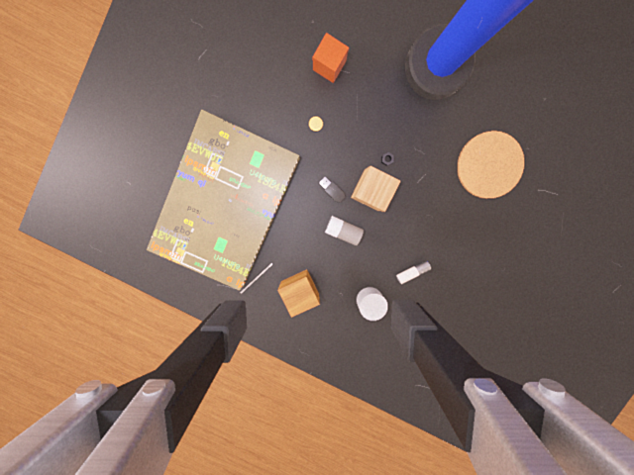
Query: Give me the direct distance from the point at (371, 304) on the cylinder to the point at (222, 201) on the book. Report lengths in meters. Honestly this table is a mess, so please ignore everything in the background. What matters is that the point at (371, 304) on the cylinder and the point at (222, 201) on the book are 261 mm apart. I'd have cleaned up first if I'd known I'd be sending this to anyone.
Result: 0.261 m
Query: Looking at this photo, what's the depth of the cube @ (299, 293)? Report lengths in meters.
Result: 0.381 m
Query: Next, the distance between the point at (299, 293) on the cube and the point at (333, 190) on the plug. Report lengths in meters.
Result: 0.155 m
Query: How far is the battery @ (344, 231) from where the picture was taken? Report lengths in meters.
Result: 0.389 m
